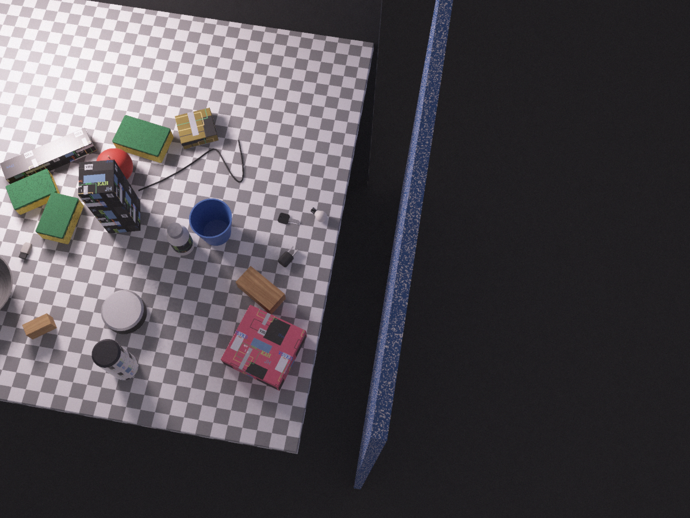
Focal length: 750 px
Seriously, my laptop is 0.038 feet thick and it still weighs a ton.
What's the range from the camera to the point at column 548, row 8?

8.9 feet

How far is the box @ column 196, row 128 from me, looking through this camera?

5.3 feet

